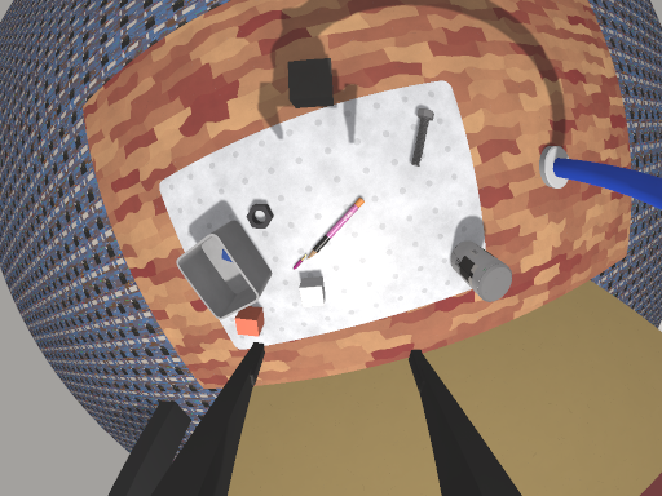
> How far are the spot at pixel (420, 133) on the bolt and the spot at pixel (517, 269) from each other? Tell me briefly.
Straight line: 36 cm.
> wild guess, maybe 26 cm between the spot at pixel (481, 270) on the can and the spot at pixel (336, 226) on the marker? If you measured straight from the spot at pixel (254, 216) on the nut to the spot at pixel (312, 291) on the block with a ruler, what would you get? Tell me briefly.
Around 16.3 cm, point to point.
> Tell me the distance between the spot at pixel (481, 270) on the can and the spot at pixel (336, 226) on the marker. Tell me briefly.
Somewhere around 24.3 cm.
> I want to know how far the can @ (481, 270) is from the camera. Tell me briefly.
Looks like 34.3 cm.
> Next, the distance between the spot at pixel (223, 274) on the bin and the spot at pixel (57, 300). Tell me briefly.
I get 249.3 cm.
